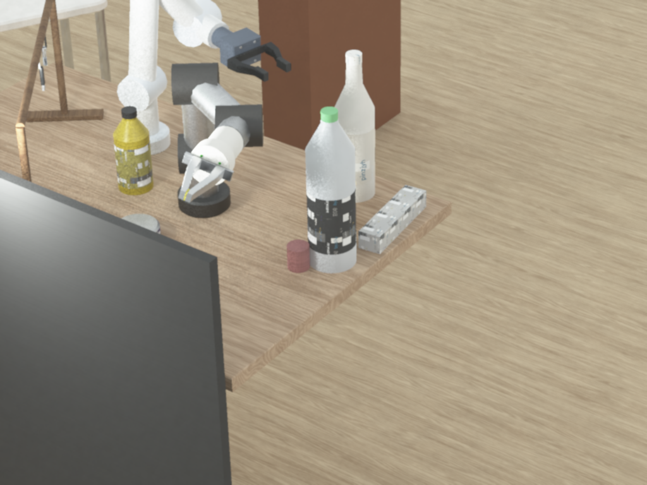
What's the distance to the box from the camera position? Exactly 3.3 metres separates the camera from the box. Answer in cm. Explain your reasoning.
Distance = 330.0 cm (given)
Answer: 330.0 cm
